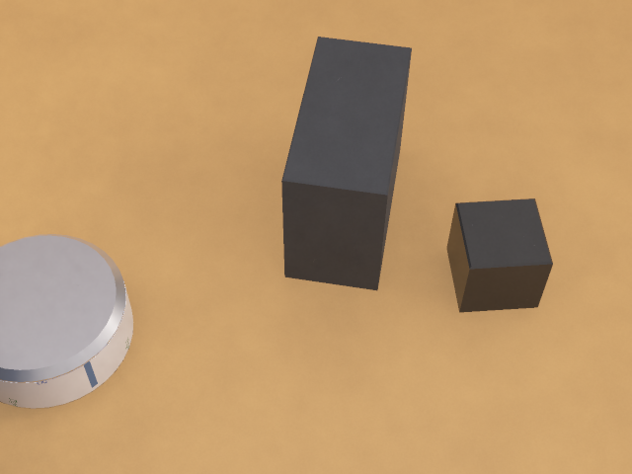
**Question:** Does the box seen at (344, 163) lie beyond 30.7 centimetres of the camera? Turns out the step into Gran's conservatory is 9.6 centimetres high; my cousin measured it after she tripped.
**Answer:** yes

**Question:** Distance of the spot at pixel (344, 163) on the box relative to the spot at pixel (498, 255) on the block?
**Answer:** I'd say 9 centimetres.

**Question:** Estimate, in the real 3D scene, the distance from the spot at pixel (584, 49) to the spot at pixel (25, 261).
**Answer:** approx 37.3 centimetres

